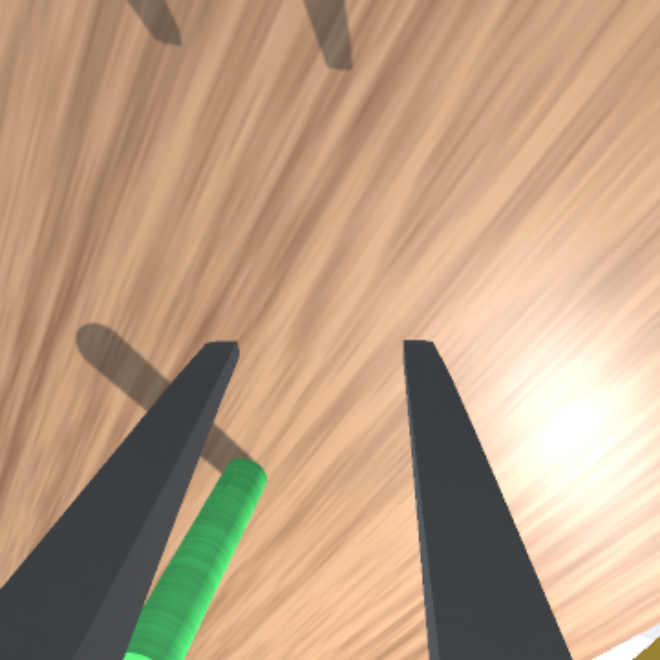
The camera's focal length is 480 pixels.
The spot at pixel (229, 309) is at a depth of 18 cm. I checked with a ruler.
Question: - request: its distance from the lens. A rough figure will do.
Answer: 18 cm

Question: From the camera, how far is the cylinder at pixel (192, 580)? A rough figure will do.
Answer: 17 cm

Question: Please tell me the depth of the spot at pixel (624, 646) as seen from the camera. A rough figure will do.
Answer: 22 cm

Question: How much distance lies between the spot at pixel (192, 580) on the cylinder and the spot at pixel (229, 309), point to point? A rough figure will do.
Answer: 9 cm

